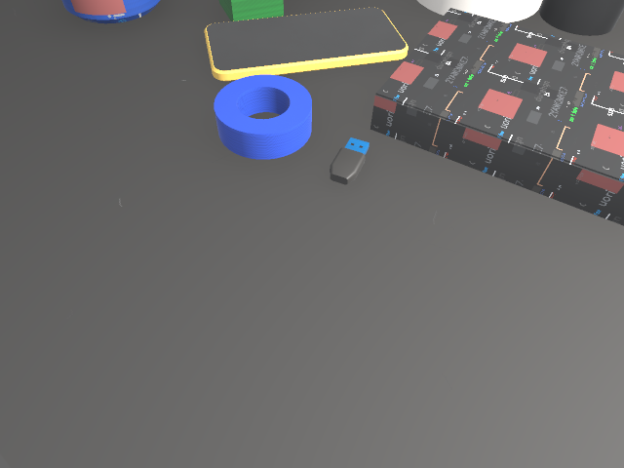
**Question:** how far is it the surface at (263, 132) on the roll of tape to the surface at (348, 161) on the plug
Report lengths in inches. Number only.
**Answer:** 2

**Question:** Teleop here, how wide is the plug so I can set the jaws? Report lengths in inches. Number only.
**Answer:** 0.6

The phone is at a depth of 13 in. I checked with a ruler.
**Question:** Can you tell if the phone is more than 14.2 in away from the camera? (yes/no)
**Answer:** no

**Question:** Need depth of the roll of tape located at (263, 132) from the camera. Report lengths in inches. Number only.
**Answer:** 9.9

